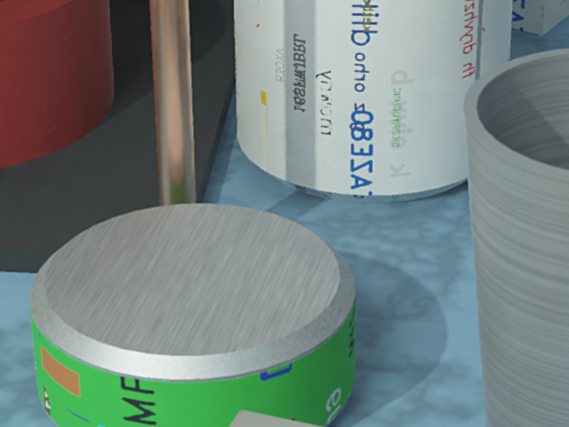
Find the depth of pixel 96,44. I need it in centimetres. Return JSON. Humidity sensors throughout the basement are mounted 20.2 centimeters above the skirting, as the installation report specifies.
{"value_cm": 63.6}

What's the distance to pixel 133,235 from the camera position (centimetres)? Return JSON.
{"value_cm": 52.8}

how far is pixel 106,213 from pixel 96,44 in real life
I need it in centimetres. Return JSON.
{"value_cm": 6.9}

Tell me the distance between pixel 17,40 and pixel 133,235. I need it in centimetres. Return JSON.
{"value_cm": 10.6}

